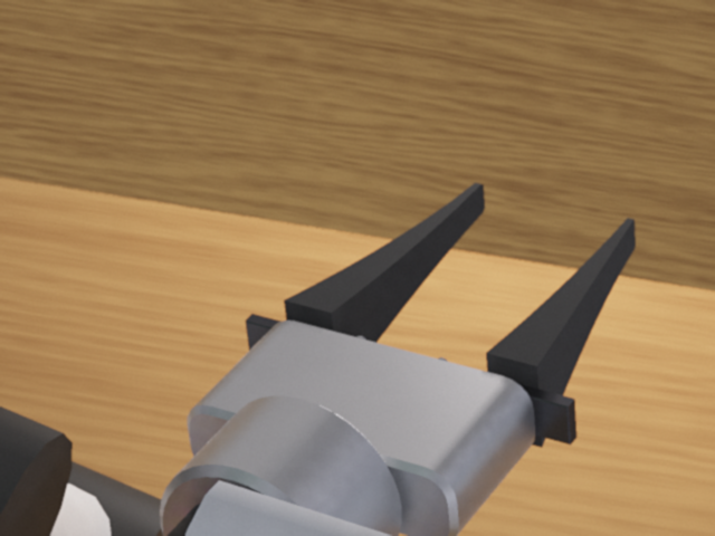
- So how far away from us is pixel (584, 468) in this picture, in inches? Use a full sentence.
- The range from the camera to pixel (584, 468) is 55.7 inches.
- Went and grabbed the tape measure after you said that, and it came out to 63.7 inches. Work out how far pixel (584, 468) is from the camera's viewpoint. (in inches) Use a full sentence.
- The range from the camera to pixel (584, 468) is 63.7 inches.
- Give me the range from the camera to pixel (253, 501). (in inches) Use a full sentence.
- The camera is separated from pixel (253, 501) by 34.4 inches.
